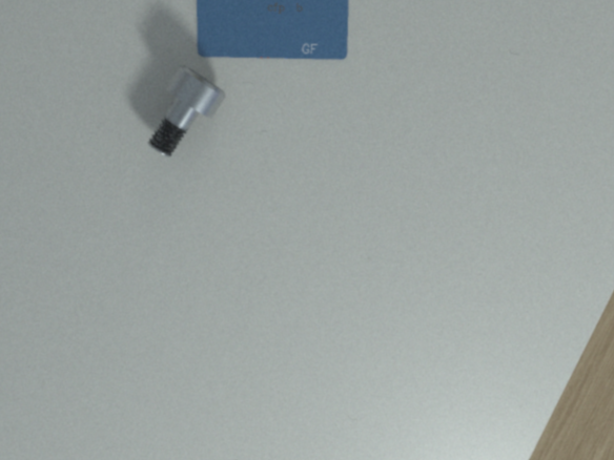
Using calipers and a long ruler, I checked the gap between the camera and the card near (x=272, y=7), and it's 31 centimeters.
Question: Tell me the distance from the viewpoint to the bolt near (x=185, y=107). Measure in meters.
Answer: Around 0.3 m.

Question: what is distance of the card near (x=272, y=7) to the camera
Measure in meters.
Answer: 0.31 m.

